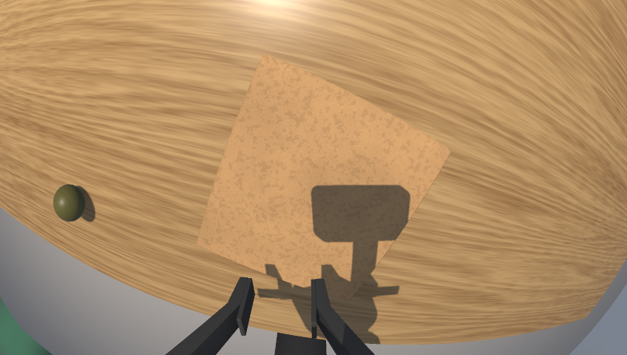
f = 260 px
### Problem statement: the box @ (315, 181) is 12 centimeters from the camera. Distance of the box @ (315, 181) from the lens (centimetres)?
12

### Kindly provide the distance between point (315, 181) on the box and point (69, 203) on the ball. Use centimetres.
21.3

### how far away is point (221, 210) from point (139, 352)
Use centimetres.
196.2

